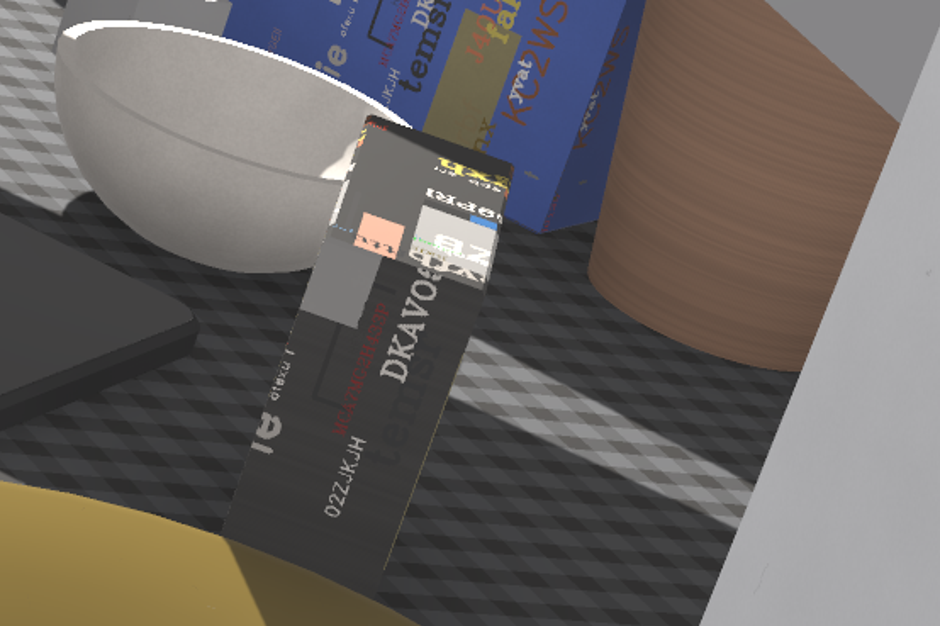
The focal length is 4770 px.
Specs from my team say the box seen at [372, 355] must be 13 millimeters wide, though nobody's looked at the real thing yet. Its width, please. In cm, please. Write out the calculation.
Distance from the camera ≈ 79.8 cm
Opposite edges: (292, 328), (452, 385)
Span in pixels = √((452 - 292)² + (385 - 328)²) = 170 px
Actual span = distance from the camera · span in pixels / focal length = 79.8 · 170 / 4770 = 2.8 cm
